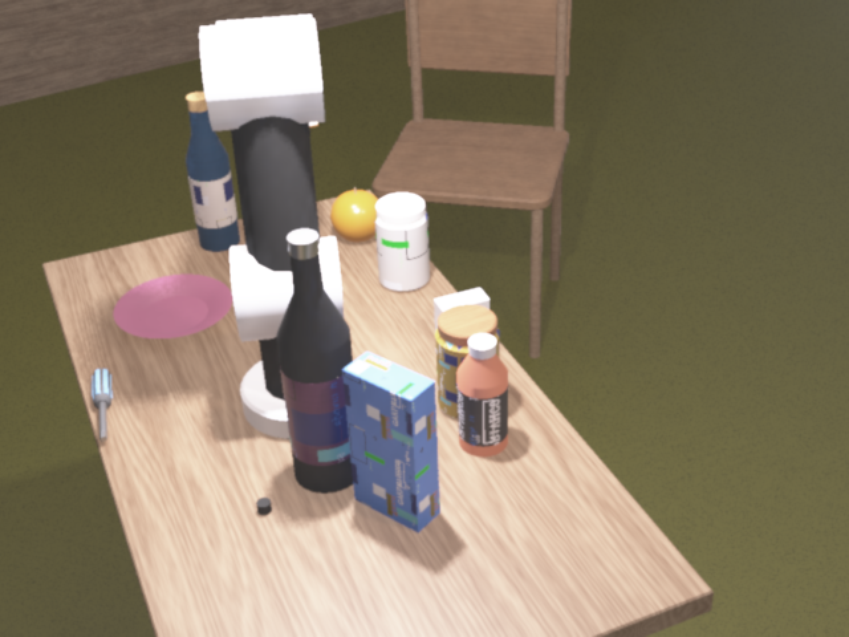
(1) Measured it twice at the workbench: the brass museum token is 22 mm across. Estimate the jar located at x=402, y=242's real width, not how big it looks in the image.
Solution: Approximately 68 mm
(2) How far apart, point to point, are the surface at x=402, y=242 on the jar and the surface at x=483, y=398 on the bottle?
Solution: Approximately 358 mm
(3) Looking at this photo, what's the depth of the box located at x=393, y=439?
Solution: Approximately 1165 mm
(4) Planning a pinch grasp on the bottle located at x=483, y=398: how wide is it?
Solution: Approximately 54 mm
